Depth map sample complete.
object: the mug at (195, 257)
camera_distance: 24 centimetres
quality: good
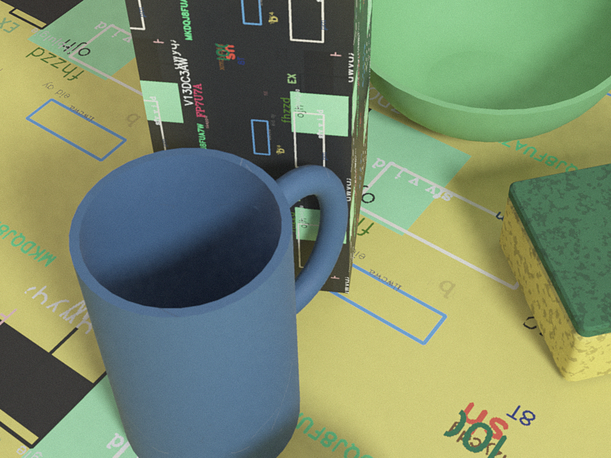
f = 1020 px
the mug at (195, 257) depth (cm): 24
